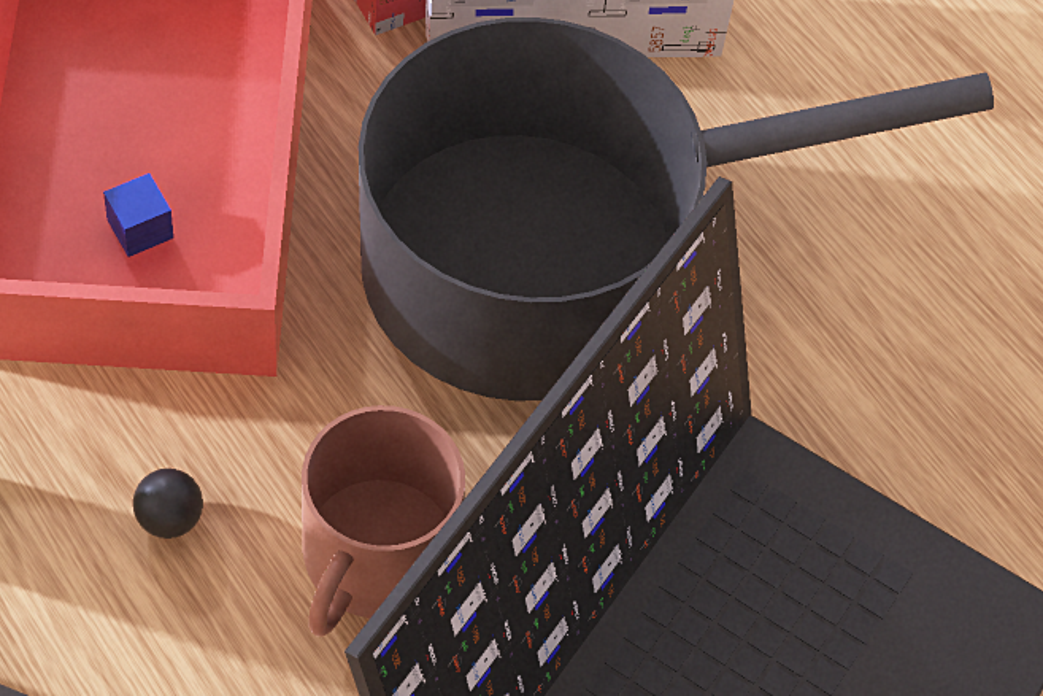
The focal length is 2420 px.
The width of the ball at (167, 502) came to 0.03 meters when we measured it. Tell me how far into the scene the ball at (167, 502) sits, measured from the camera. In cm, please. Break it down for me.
True span = 3.0 cm, as given
Edge pixels: (134, 503), (202, 503)
Span in pixels = 202 - 134 = 68 px
Depth = focal length × true span / span in pixels = 2420 × 3.0 / 68 = 106.8 cm
